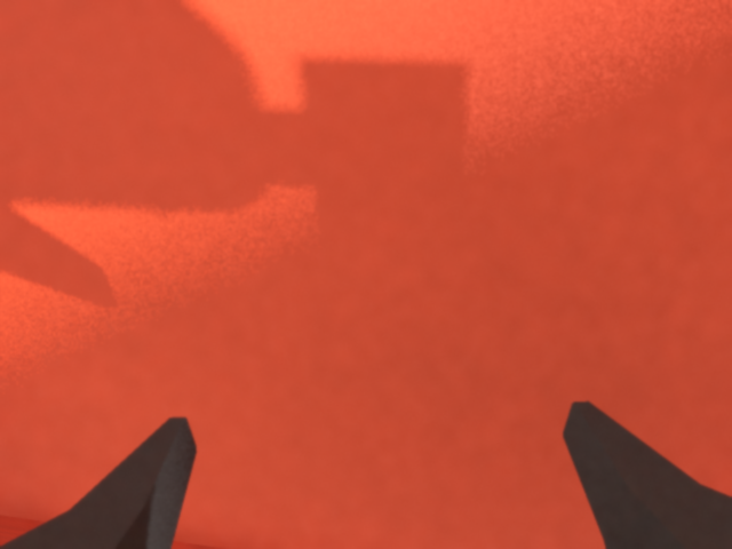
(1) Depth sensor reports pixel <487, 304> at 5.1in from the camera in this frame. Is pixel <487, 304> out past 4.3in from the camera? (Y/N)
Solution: Y
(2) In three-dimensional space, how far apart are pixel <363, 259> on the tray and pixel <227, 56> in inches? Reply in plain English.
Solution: It comes to 2.2in.
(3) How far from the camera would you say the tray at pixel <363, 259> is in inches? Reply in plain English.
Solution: It's 4.8in away.
